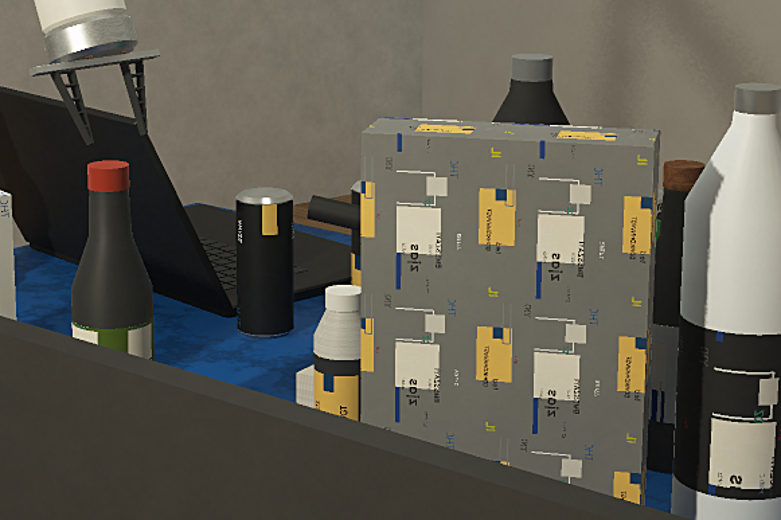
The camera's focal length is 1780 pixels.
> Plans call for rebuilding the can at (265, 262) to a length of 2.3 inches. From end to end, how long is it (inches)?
5.4
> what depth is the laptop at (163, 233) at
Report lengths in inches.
66.8
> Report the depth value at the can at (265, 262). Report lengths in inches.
64.2
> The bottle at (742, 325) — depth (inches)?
45.6
